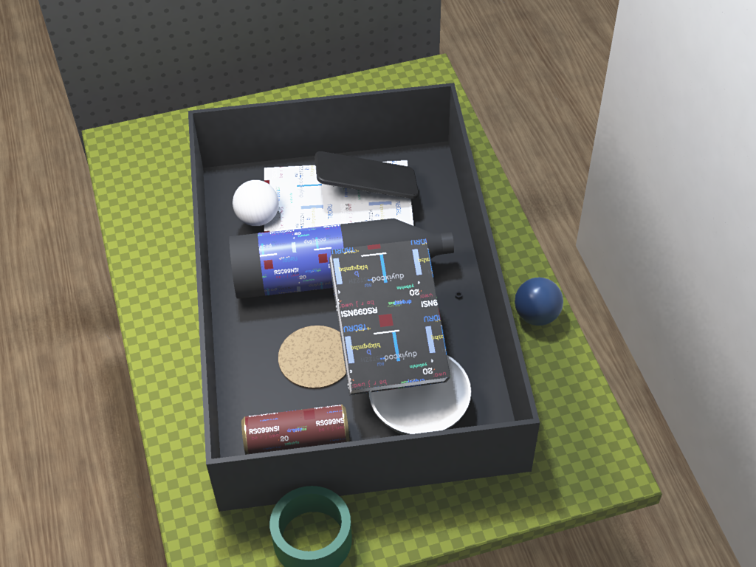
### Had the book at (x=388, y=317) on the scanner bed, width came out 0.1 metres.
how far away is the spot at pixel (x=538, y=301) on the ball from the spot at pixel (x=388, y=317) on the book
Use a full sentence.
The 3D distance between the spot at pixel (x=388, y=317) on the book and the spot at pixel (x=538, y=301) on the ball comes to 0.16 metres.

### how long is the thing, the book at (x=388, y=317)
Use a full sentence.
The span of the book at (x=388, y=317) along its longest direction is 0.15 metres.

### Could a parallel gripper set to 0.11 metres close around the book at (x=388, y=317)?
Yes

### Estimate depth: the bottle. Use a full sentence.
The bottle has a depth from the camera of 1.25 metres.

